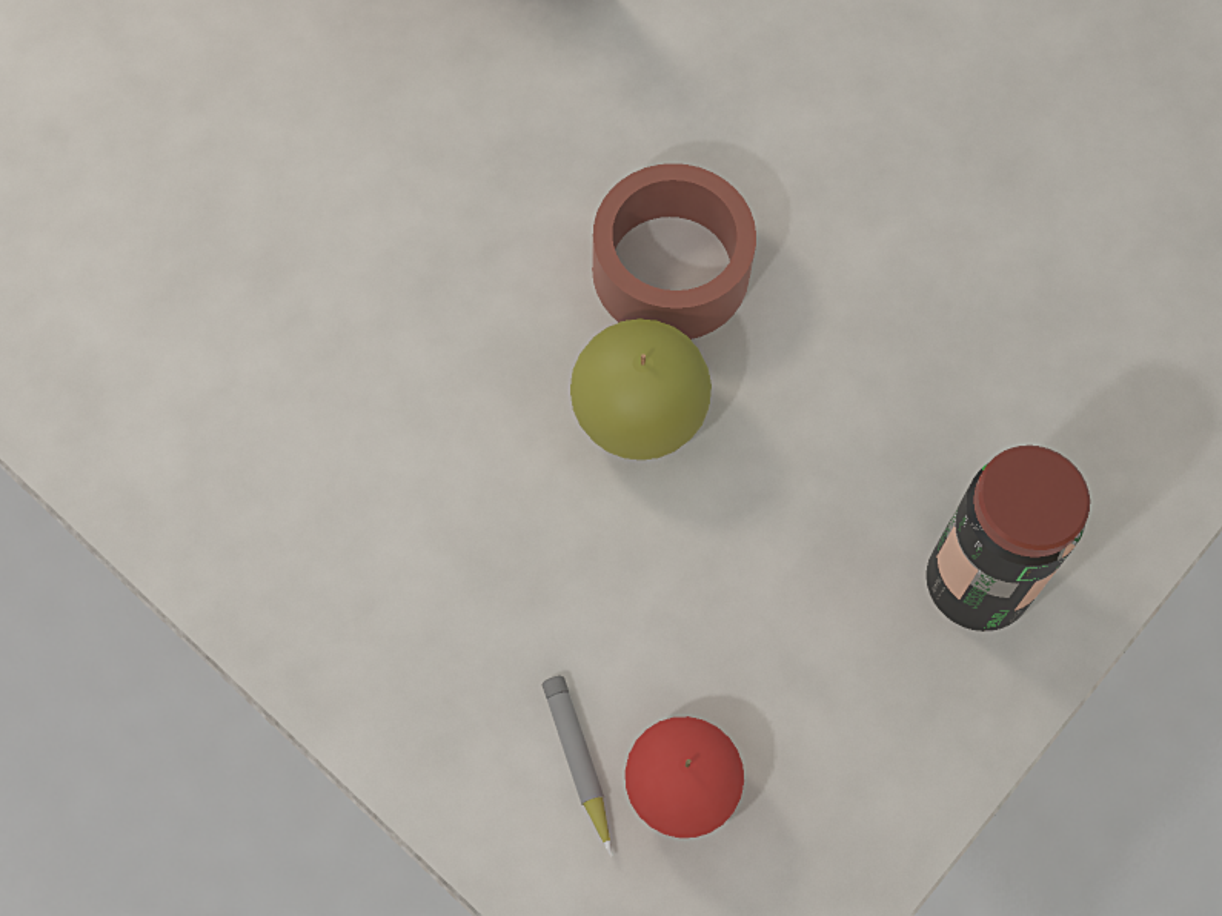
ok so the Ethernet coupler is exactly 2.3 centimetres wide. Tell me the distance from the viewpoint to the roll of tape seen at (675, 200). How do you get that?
Actual size ≈ 9.7 cm
Endpoints: (593, 232), (750, 264)
Size in the image = sqrt((750 - 593)^2 + (264 - 232)^2) = 160 px
Focal length ≈ 1870 px
Depth = focal length * actual size / size in the image = 1870 * 9.7 / 160 = 113.4 cm
